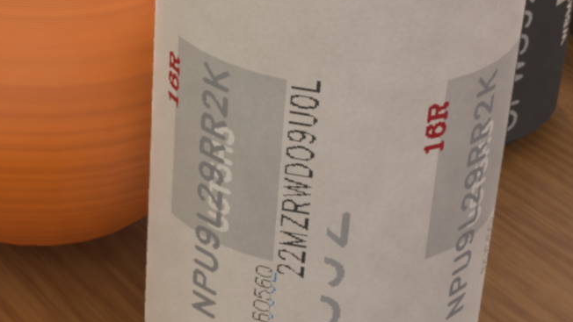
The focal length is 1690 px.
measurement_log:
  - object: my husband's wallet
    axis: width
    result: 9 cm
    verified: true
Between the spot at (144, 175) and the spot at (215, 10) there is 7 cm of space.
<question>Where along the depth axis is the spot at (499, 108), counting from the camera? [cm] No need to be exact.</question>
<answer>~30 cm</answer>
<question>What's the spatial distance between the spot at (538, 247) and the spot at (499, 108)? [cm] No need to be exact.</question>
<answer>~9 cm</answer>
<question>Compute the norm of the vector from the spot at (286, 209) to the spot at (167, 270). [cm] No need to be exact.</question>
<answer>~4 cm</answer>
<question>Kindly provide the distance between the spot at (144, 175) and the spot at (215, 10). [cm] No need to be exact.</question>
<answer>7 cm</answer>
